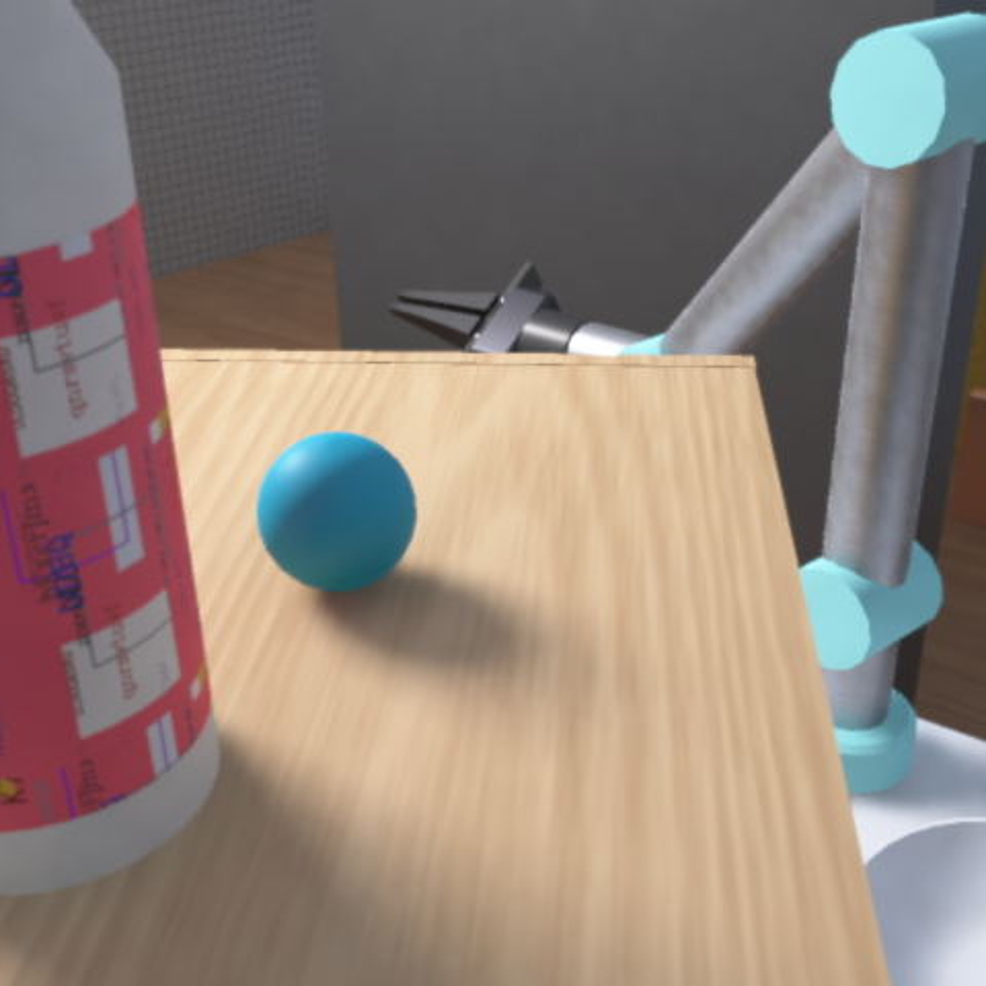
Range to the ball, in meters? 0.305 metres
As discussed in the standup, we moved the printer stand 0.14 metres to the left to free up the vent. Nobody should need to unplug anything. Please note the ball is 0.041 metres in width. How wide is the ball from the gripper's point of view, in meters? 0.041 metres
